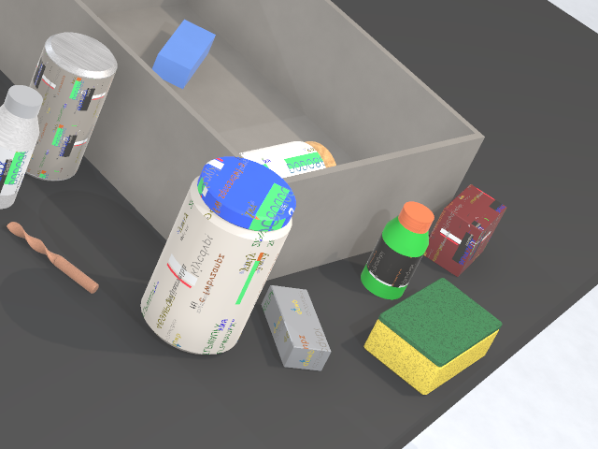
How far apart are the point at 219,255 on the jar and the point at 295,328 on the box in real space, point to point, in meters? 0.14 m
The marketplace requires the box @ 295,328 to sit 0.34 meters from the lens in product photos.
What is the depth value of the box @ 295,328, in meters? 1.71 m
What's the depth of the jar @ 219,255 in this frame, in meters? 1.61 m
